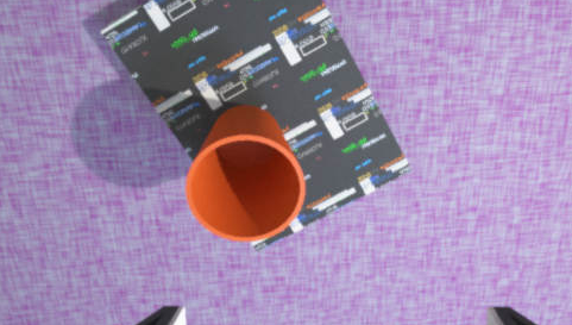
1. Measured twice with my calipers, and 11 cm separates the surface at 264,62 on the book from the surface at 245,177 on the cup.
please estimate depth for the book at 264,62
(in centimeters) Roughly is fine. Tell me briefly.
56 cm.
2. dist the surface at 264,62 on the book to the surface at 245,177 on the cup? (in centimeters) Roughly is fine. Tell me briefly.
The stated value is 11 cm.
